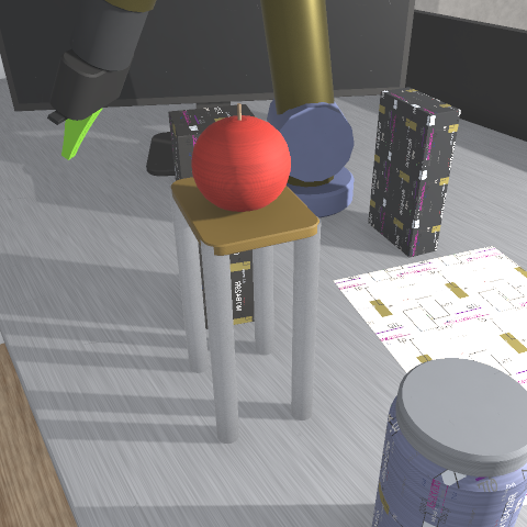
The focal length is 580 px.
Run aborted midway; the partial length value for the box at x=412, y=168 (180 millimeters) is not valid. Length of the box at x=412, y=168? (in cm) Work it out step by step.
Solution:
Depth ≈ 65.8 cm
Edge pixels: (396, 246), (422, 93)
Size in the image = √((422 - 396)² + (246 - 93)²) = 155 px
Physical size = depth × size in the image / focal length = 65.8 × 155 / 580 = 17.6 cm
